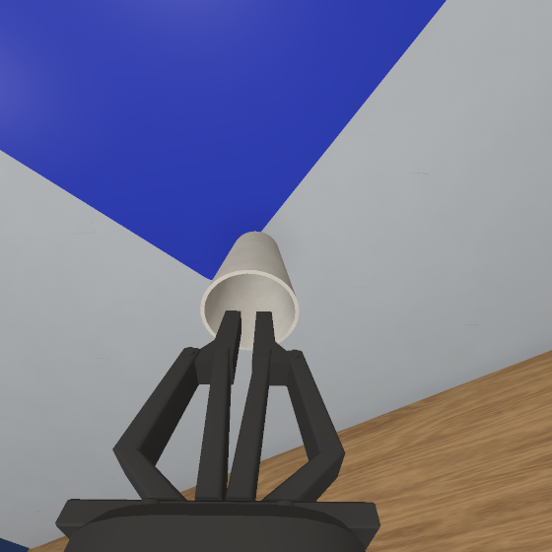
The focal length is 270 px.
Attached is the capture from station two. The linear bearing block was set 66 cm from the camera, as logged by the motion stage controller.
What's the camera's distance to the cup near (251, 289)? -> 28.8 cm.
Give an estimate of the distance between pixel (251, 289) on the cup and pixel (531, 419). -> 39.9 cm.
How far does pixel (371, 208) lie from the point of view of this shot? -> 28.7 cm.
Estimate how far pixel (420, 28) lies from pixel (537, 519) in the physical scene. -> 48.9 cm.
